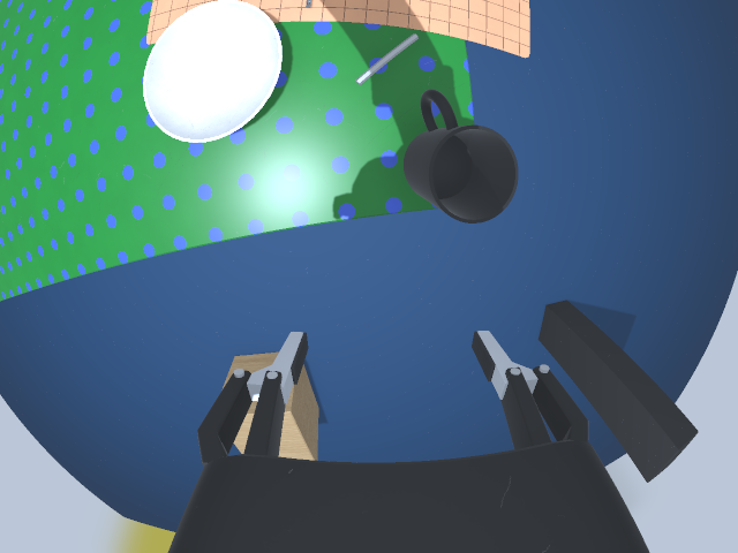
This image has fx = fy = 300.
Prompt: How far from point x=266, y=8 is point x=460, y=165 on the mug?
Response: 26.2 cm

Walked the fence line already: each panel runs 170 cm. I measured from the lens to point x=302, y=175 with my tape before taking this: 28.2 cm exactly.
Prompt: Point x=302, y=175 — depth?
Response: 28.2 cm

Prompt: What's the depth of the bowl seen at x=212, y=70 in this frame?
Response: 21.9 cm

